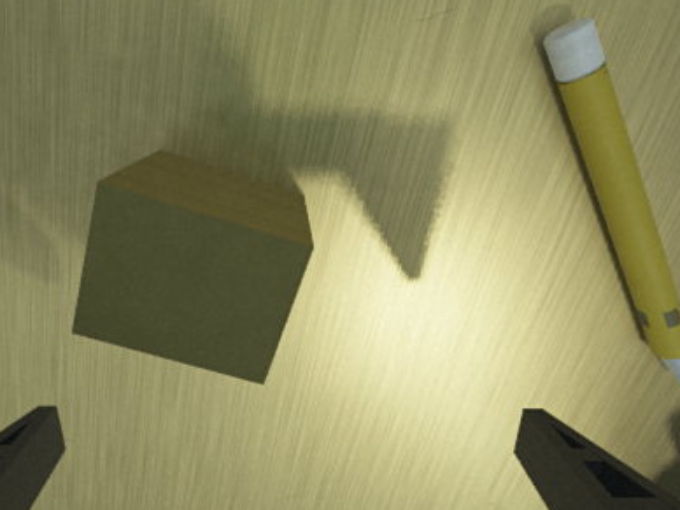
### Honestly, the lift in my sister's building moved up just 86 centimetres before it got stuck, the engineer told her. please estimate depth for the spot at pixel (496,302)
About 14.8 centimetres from the camera.

